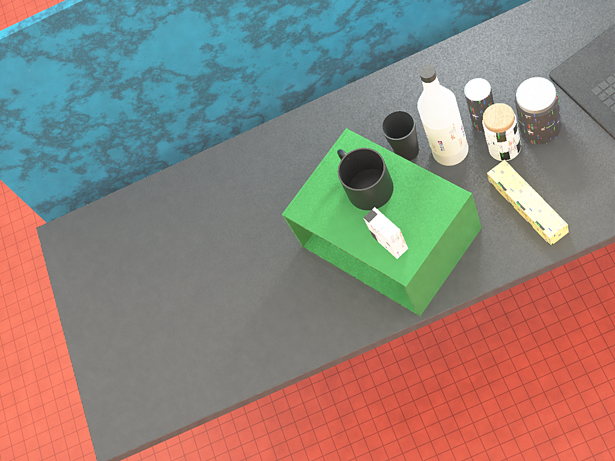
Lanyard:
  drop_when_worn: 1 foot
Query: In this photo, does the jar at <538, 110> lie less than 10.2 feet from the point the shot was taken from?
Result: yep
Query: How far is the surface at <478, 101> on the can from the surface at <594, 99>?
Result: around 0.8 feet
